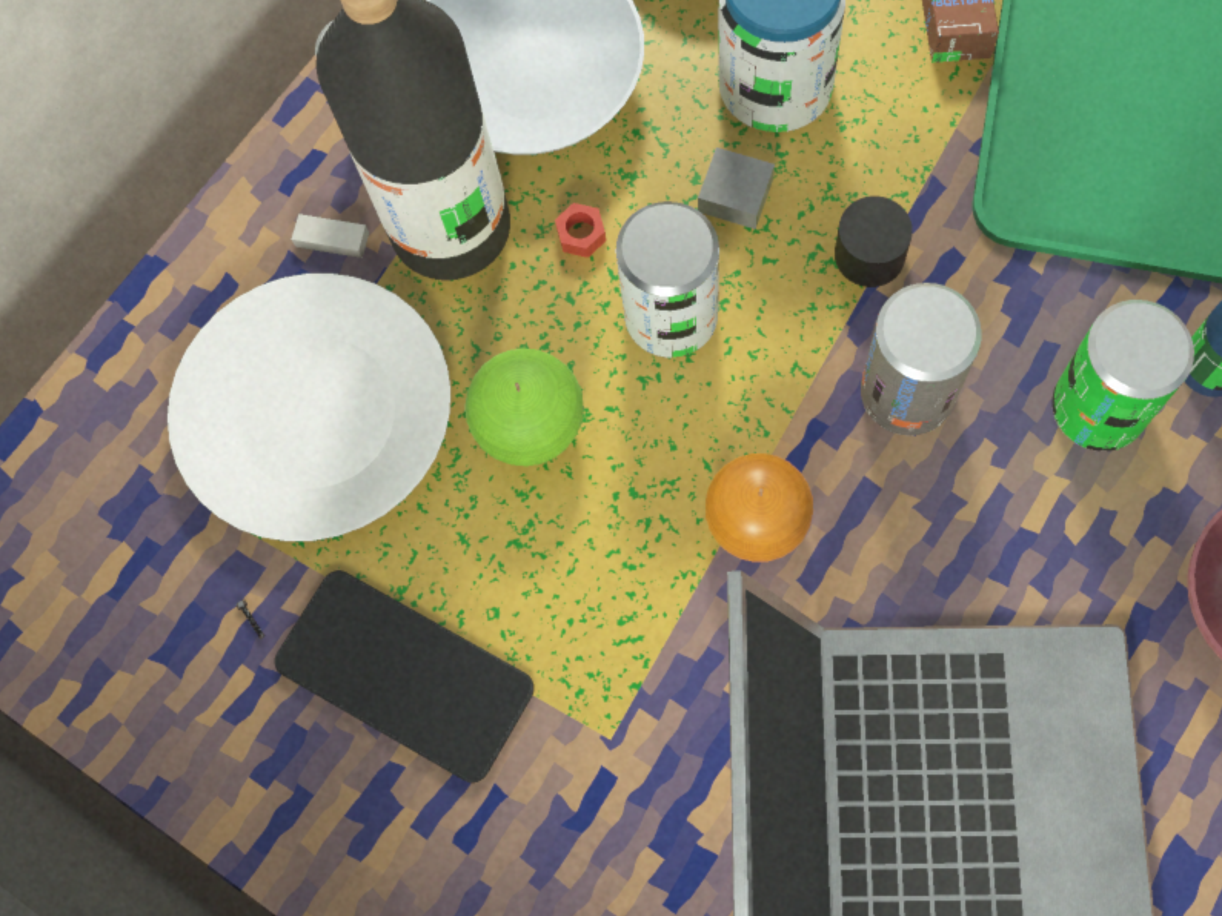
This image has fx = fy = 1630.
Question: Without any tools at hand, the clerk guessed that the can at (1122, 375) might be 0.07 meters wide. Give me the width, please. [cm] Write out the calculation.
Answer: Distance: about 101.6 cm
Endpoints: (1080, 345), (1163, 407)
Apparent span = sqrt((1163 - 1080)^2 + (407 - 345)^2) = 104 px
True span = distance * apparent span / focal length = 101.6 * 104 / 1630 = 6.5 cm
